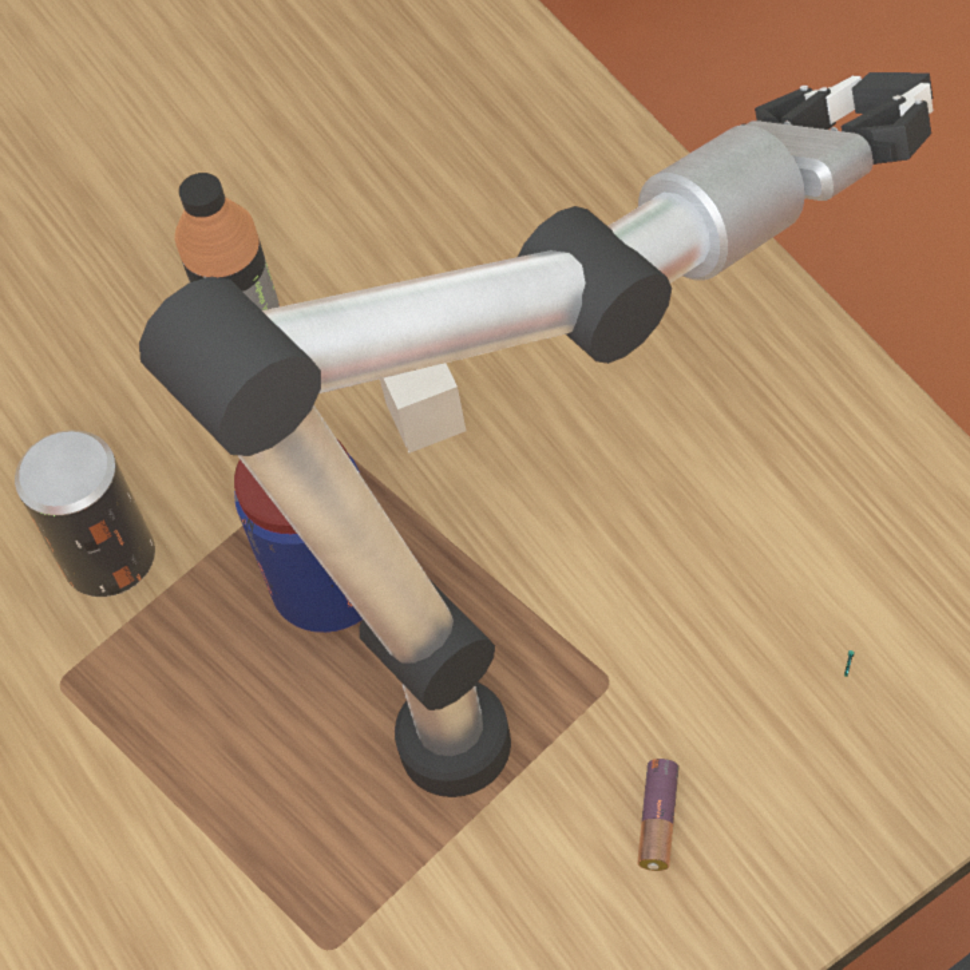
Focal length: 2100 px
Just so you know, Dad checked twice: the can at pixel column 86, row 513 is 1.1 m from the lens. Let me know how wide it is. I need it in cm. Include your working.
Distance from the camera ≈ 110.0 cm (from the question)
Opposite edges: (42, 535), (130, 491)
Span in the image = √((130 - 42)² + (535 - 491)²) = 98 px
Physical span = distance from the camera × span in the image / focal length = 110.0 × 98 / 2100 = 5.1 cm
